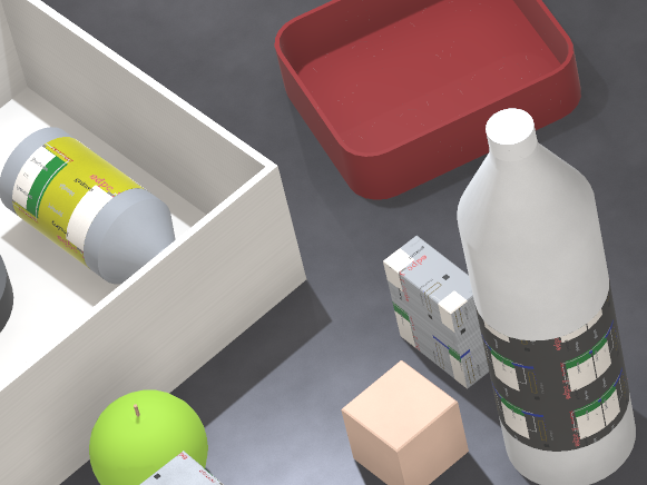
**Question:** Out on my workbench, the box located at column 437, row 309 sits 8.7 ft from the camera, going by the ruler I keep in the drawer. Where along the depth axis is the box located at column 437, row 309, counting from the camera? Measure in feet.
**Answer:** 8.7

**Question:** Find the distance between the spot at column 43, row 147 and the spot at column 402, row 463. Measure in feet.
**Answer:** 1.1

